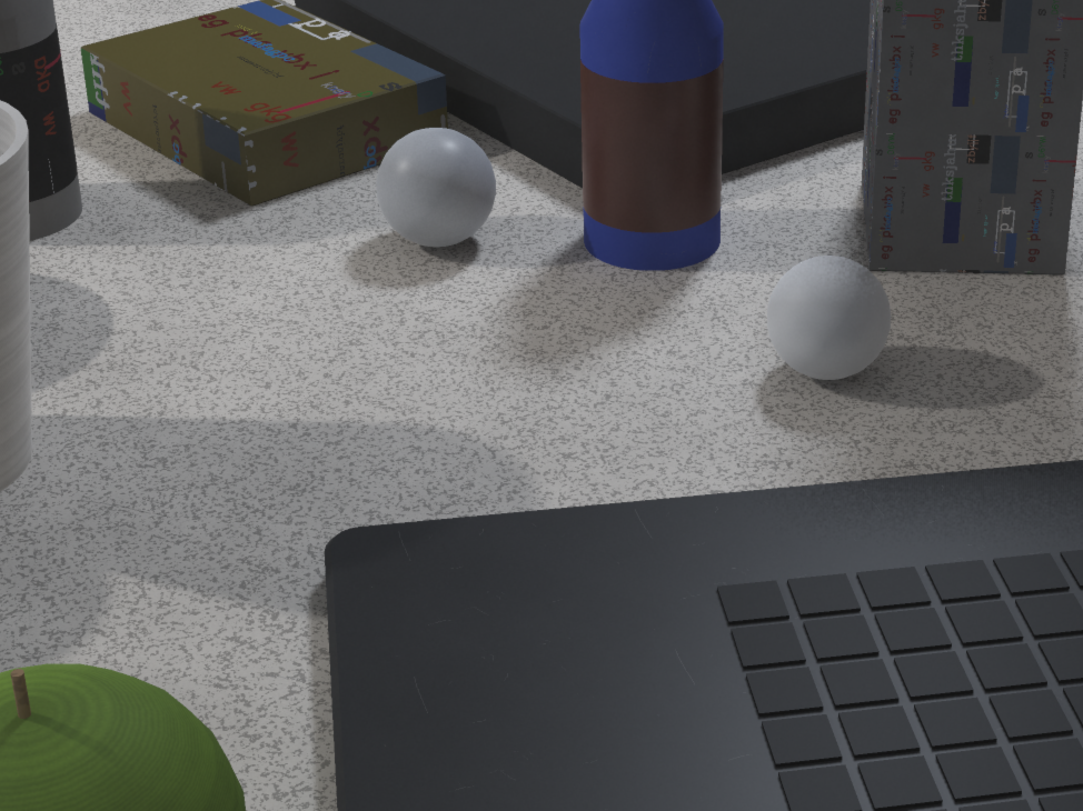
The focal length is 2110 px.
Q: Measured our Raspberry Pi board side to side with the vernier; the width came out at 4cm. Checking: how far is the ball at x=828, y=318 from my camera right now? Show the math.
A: Physical size ≈ 3.9 cm
Endpoints: (767, 317), (890, 317)
Size in the image = 890 - 767 = 123 px
Distance from the camera = focal length · physical size / size in the image = 2110 · 3.9 / 123 = 66.9 cm
